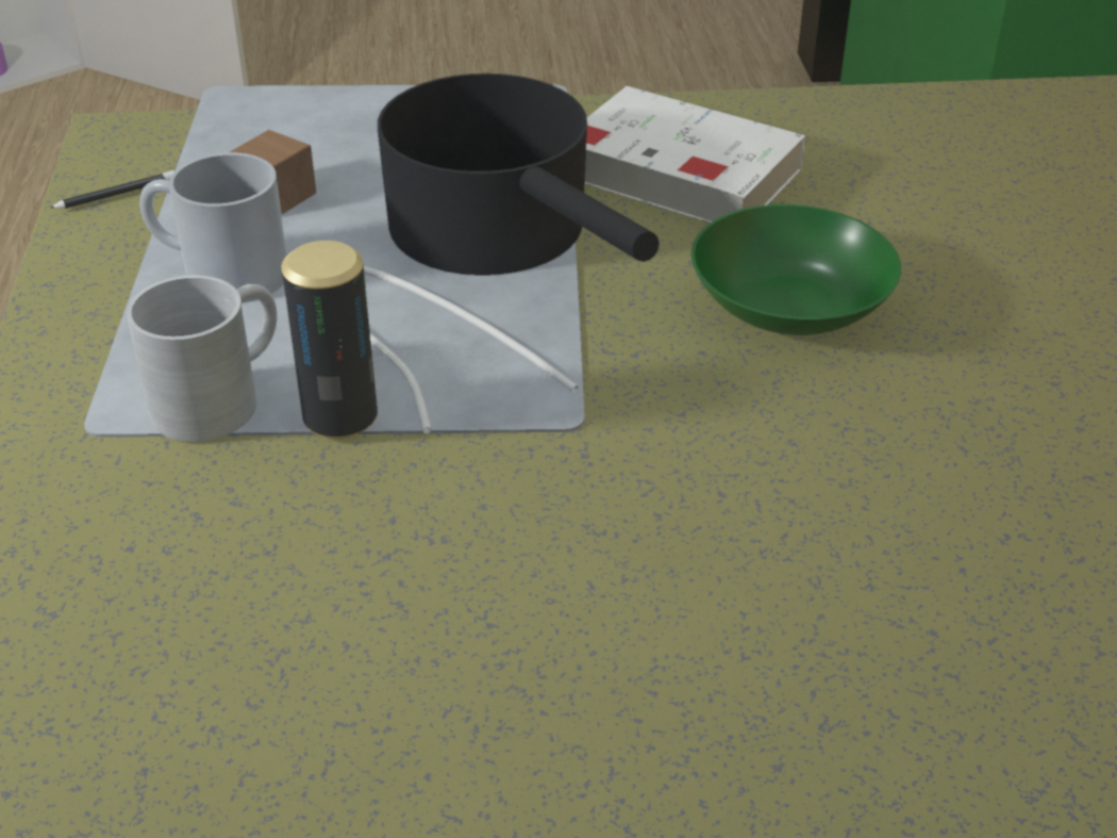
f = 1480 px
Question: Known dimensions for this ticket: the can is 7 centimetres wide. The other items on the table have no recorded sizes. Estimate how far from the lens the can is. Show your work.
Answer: Actual size ≈ 7.0 cm (as stated)
Opposite edges: (292, 343), (369, 335)
Apparent size = √((369 − 292)² + (343 − 335)²) = 77 px
Distance = focal length × actual size / apparent size = 1480 × 7.0 / 77 = 134.5 cm
